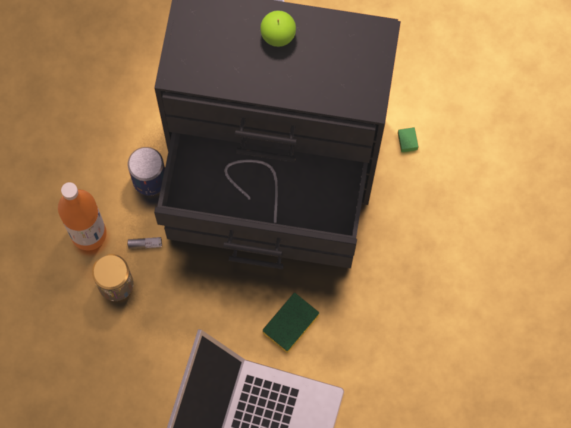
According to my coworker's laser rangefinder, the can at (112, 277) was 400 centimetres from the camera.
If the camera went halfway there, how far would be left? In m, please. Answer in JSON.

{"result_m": 2}

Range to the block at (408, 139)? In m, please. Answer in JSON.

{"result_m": 4.25}

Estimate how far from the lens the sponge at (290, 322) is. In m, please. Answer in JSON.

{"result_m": 4.08}

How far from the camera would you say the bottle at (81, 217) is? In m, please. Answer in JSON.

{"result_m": 3.91}

